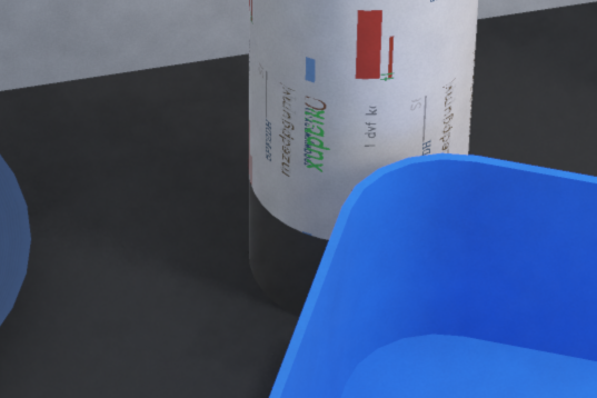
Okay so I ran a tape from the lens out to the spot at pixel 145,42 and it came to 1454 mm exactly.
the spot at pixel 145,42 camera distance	1454 mm
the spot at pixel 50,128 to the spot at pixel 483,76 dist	165 mm
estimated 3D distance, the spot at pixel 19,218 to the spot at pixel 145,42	381 mm
